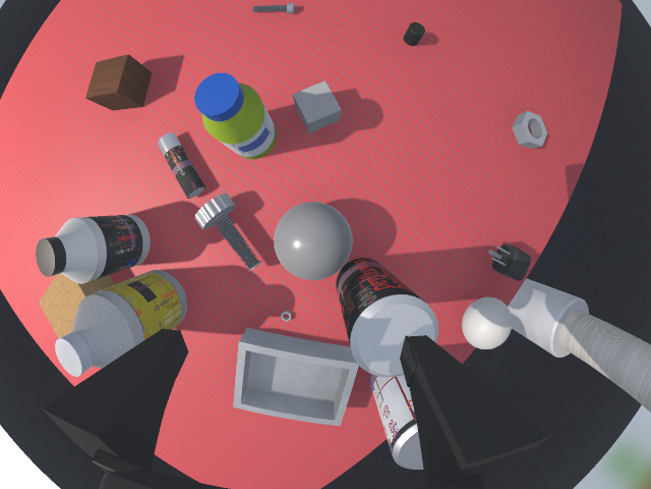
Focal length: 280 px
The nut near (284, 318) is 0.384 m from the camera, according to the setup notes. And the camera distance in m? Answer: 0.384
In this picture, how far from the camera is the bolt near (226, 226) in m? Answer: 0.34
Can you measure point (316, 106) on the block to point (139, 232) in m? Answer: 0.295
